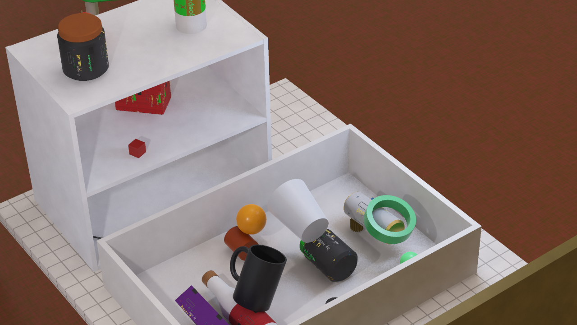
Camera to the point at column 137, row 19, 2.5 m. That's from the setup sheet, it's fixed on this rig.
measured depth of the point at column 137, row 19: 2.5 m.
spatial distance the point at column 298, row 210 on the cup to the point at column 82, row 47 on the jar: 0.51 m.
